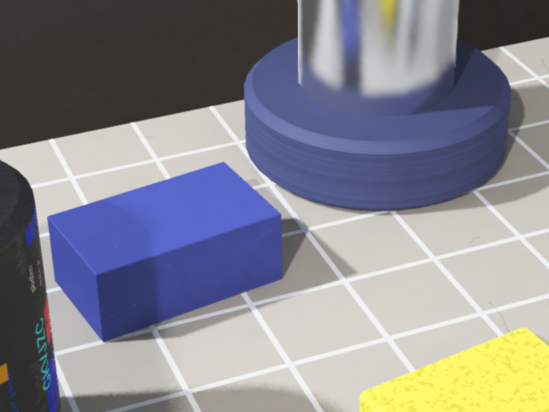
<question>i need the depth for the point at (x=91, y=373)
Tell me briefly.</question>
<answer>Roughly 522 millimeters.</answer>
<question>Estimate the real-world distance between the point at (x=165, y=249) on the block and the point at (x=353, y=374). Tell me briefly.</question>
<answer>Close to 85 millimeters.</answer>
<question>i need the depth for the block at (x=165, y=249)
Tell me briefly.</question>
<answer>Roughly 533 millimeters.</answer>
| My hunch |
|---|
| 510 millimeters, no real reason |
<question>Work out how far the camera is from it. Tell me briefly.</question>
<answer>Roughly 533 millimeters from the viewpoint.</answer>
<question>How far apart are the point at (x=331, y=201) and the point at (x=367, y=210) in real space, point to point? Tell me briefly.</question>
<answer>Close to 16 millimeters.</answer>
